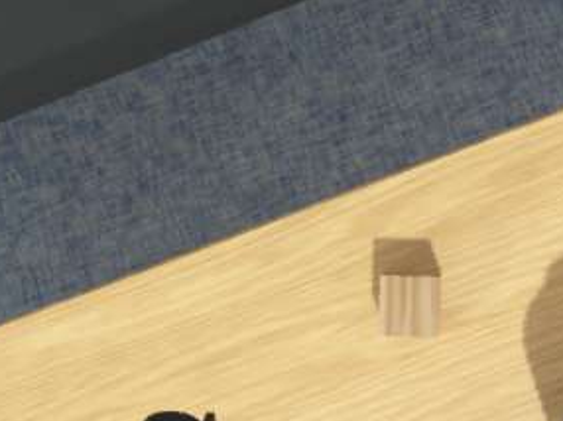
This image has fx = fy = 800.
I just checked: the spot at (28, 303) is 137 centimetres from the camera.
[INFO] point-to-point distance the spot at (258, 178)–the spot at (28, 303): 43 centimetres
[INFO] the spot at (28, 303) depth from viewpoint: 137 centimetres
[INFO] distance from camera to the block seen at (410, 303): 45 centimetres
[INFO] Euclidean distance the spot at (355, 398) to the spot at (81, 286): 93 centimetres
